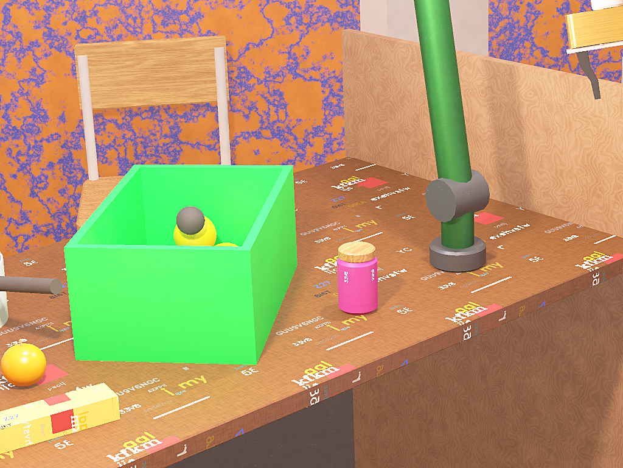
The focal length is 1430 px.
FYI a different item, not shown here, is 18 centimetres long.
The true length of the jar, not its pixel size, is 11 centimetres.
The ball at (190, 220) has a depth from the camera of 218 centimetres.
